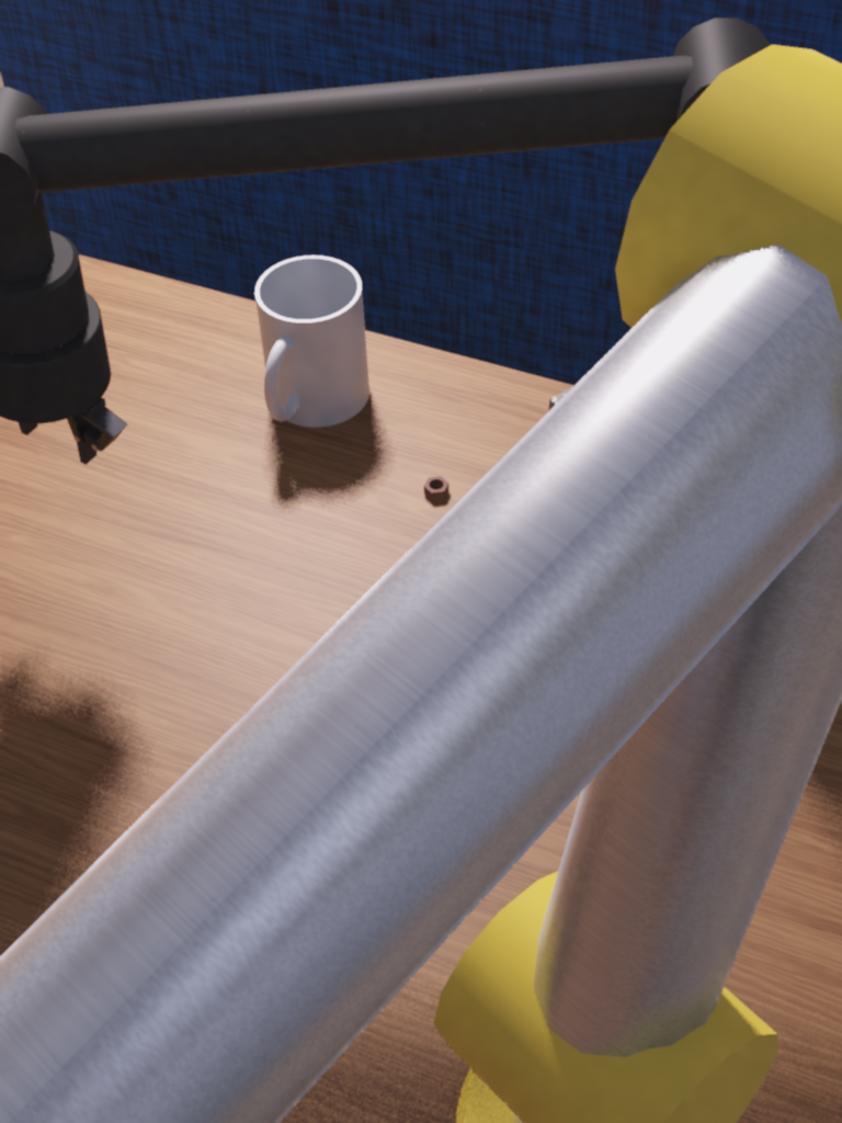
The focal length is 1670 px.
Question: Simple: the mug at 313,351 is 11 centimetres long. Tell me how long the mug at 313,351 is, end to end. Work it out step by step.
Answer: Actual size: about 11.0 cm (from the question)
So the length is 11.0 cm.
